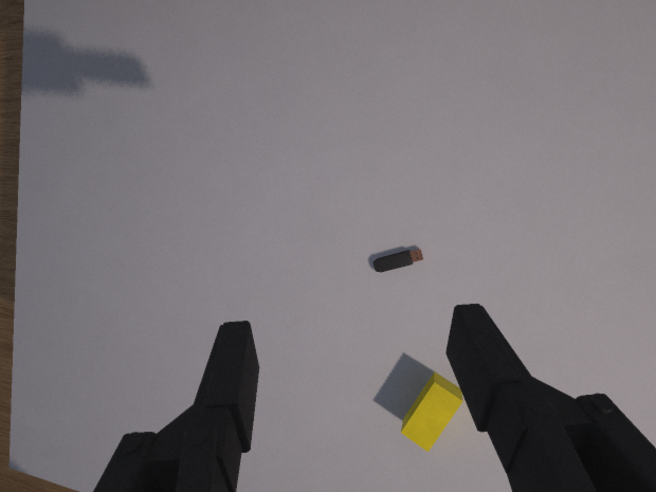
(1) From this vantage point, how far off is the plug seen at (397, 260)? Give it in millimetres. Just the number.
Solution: 411
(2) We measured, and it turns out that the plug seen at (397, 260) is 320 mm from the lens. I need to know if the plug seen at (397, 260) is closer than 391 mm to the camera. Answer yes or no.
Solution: Yes
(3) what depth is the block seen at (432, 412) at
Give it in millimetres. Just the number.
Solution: 299
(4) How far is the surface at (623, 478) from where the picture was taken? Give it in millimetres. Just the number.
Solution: 64
